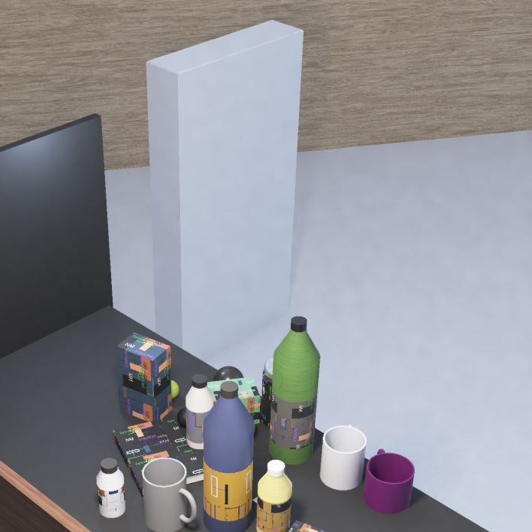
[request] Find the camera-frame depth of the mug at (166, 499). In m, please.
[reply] 1.91
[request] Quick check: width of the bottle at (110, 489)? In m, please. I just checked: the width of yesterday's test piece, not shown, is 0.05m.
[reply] 0.05
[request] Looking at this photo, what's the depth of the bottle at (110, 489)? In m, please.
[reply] 1.94
